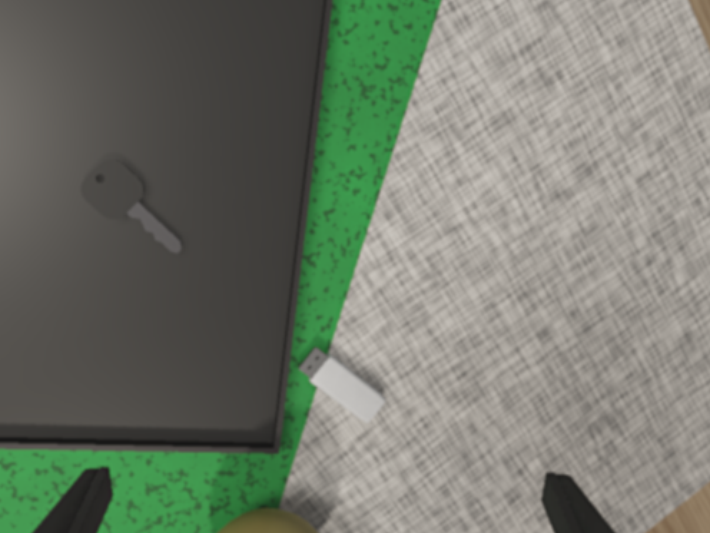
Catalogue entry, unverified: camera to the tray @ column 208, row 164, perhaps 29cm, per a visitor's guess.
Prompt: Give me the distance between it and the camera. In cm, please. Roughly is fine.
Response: 31cm

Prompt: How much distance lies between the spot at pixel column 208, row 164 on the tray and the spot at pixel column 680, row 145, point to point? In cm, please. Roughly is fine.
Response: 27cm

